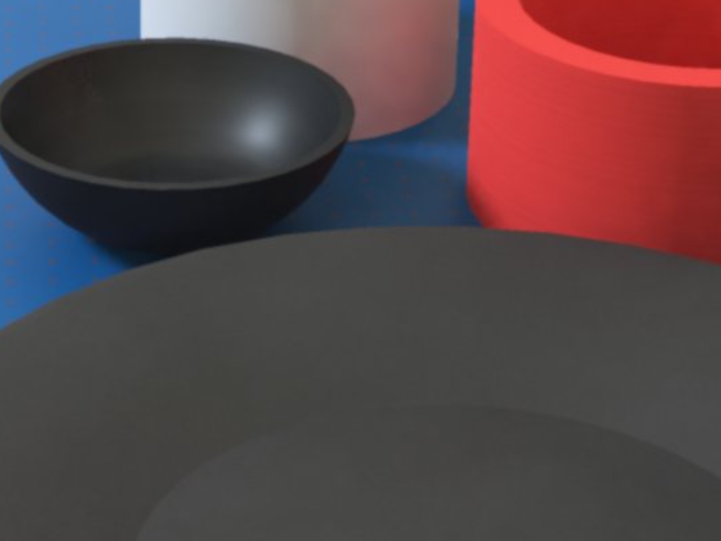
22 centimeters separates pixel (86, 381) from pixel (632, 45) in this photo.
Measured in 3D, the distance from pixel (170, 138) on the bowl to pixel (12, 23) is 11.1 centimeters.
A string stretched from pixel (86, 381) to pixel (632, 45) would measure 22 centimeters.
